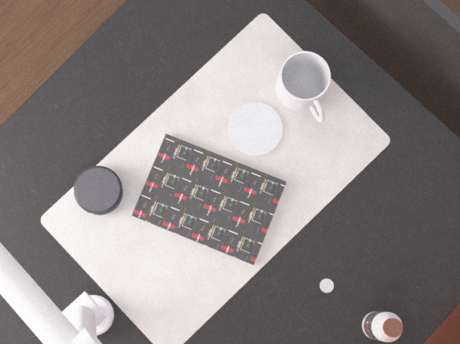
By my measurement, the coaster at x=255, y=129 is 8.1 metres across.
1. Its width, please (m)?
It looks closer to 0.1 metres, so I'd double-check that 8.1 metres.
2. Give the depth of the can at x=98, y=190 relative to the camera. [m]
1.71 metres
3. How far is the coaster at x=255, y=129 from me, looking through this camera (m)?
1.76 metres
